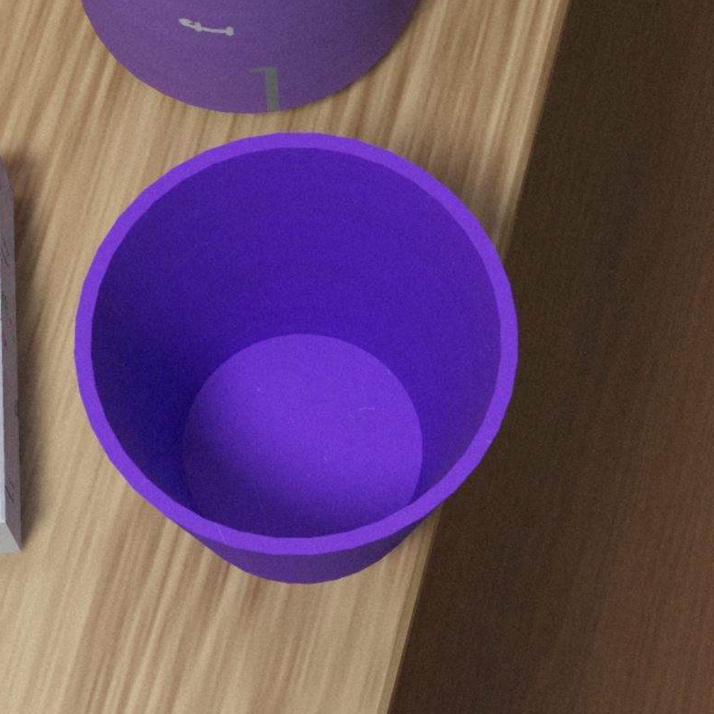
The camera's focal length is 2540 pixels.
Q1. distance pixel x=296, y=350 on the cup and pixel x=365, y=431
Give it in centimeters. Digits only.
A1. 2.3

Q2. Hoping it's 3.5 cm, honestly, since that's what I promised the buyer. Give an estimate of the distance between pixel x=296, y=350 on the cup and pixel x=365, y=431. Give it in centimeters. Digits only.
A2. 2.3

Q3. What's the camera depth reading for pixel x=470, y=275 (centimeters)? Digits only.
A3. 47.1

